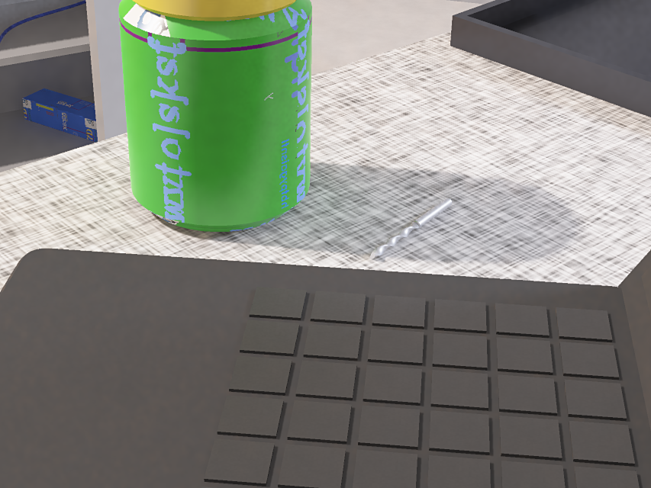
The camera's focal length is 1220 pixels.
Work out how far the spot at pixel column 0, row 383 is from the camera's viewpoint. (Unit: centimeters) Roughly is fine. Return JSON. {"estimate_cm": 35}
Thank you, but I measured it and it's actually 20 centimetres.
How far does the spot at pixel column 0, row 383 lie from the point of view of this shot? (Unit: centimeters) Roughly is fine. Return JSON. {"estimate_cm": 20}
